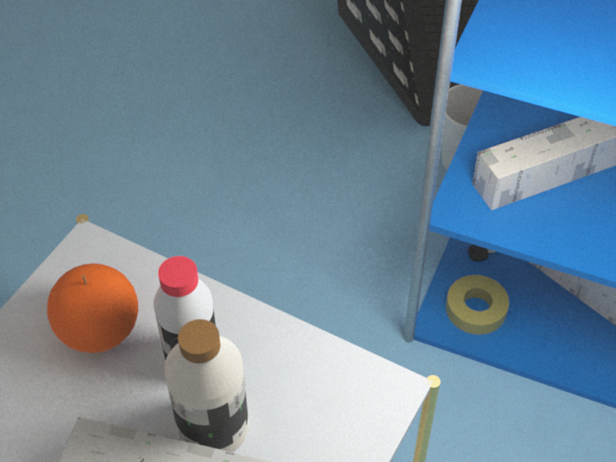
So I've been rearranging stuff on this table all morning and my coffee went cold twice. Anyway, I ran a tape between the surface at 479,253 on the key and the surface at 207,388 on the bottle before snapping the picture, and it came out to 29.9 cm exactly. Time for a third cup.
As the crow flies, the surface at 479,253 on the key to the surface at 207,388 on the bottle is 29.9 cm.
